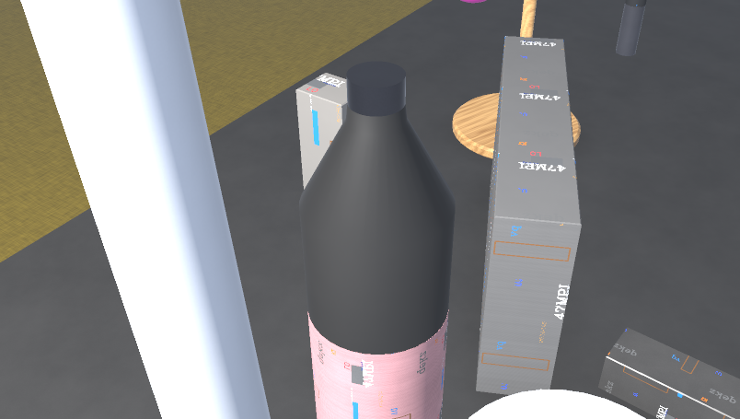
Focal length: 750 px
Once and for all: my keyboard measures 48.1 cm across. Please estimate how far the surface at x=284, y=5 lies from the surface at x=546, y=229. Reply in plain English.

My estimate is 261.3 cm.

